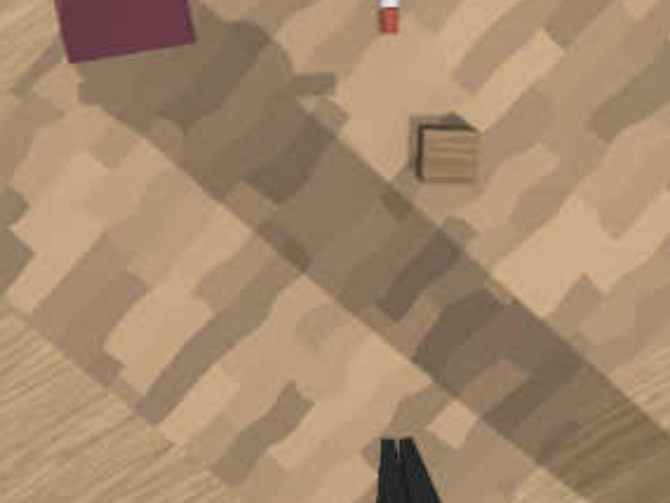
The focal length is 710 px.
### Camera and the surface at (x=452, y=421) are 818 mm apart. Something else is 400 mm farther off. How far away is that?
Going by the figure you gave, it's 1218 mm.

